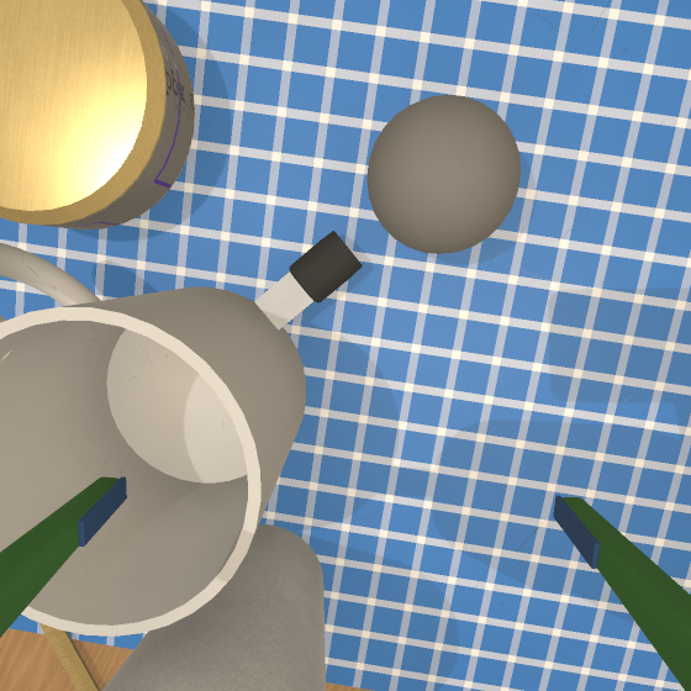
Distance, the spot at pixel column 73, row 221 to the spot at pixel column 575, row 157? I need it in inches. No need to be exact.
Roughly 7 inches
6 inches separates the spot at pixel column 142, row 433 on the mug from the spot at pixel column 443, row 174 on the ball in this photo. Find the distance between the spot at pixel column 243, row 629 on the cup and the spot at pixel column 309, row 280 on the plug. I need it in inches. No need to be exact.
Roughly 4 inches
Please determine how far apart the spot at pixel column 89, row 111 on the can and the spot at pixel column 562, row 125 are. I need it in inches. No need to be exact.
Roughly 6 inches
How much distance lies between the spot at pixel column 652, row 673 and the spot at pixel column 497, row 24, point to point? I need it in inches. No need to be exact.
Roughly 11 inches
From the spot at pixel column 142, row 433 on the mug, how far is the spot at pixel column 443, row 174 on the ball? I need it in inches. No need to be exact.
6 inches
